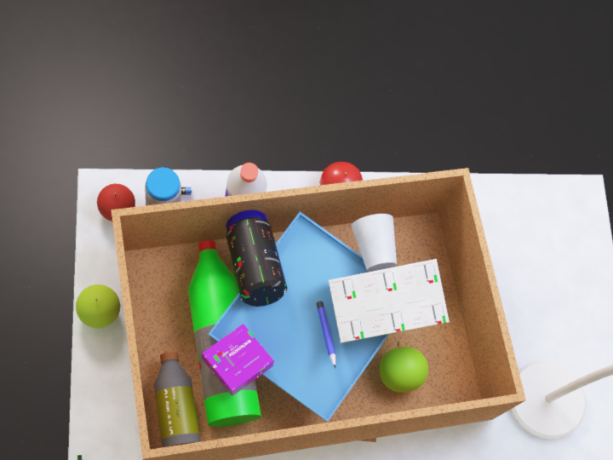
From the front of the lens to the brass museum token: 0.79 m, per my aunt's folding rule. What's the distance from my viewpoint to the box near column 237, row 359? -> approx. 1.56 m
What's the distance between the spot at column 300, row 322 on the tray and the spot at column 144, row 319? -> approx. 0.28 m
